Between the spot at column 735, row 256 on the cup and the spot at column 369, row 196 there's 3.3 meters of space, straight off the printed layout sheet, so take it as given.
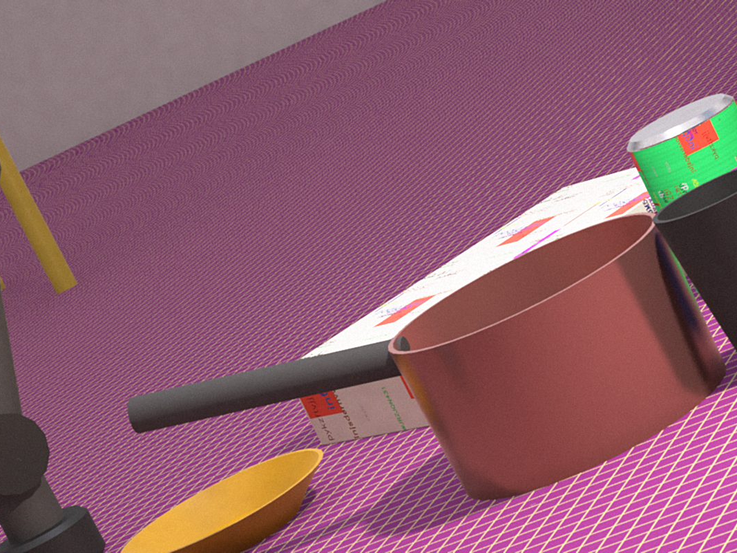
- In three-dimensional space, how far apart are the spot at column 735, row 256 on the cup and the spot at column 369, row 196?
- 3.3 meters
